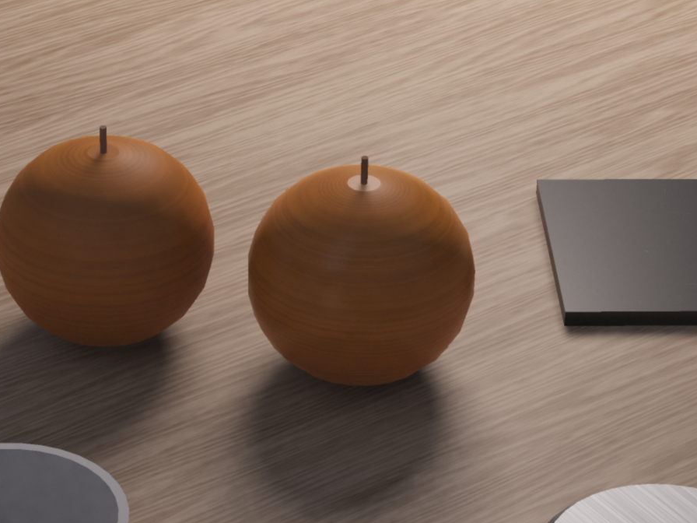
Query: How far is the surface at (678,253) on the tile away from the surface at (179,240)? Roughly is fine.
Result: Approx. 21 centimetres
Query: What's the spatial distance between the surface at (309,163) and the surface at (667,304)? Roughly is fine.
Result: Approx. 18 centimetres
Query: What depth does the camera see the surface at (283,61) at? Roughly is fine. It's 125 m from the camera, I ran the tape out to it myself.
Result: It looks closer to 125 centimetres, so I'd double-check that 125 m.
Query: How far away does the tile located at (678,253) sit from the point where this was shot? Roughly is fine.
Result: Approx. 111 centimetres
